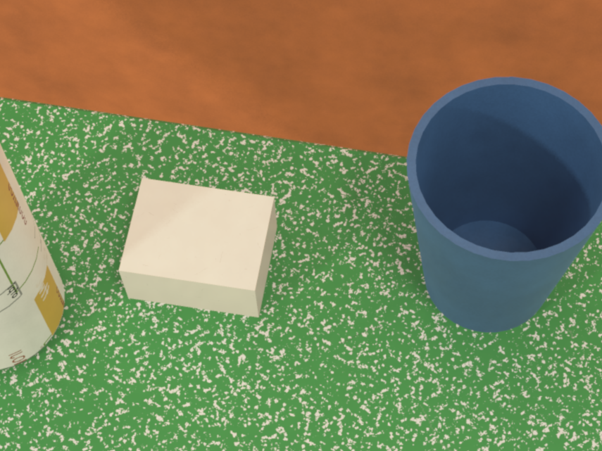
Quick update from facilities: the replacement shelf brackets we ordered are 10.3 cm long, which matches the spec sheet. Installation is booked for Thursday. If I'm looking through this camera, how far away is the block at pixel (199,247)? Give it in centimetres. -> 51.3
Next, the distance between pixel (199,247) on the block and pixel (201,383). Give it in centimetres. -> 5.1
